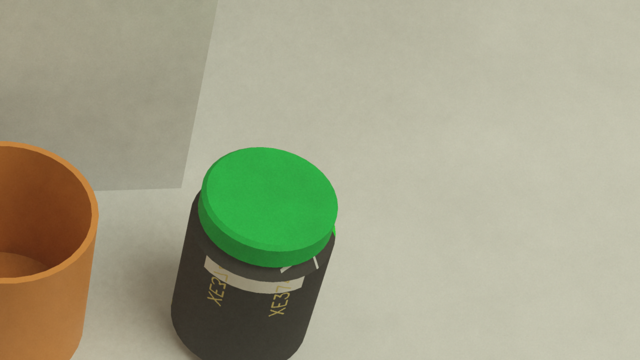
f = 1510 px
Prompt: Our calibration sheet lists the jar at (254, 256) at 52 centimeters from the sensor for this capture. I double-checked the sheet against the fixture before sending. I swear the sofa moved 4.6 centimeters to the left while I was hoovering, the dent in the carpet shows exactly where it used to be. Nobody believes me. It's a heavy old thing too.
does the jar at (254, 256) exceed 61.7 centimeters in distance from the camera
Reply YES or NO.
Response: NO

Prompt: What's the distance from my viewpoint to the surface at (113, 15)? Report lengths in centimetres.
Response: approx. 54.8 centimeters

